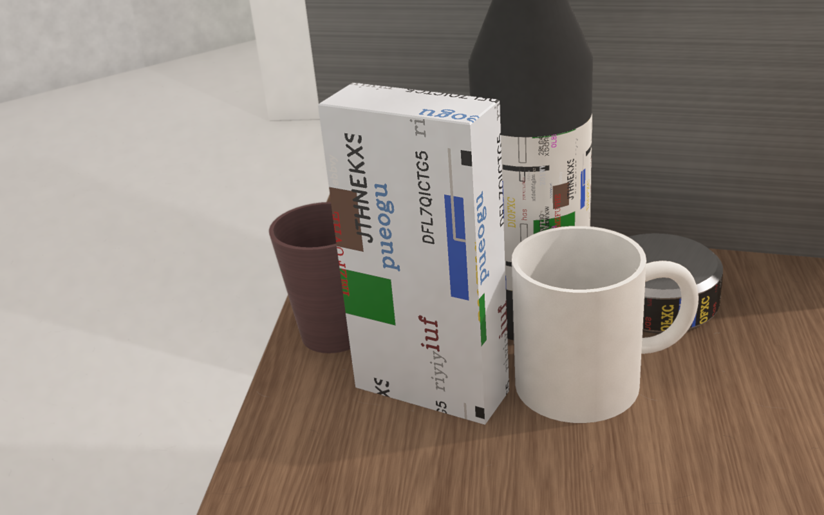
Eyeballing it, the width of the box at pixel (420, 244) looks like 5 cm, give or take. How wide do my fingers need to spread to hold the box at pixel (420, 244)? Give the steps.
Depth: about 55.1 cm
Edge pixels: (338, 256), (504, 250)
Apparent size = sqrt((504 - 338)^2 + (256 - 250)^2) = 166 px
Focal length: about 950 px
Real size = depth * apparent size / focal length = 55.1 * 166 / 950 = 9.6 cm
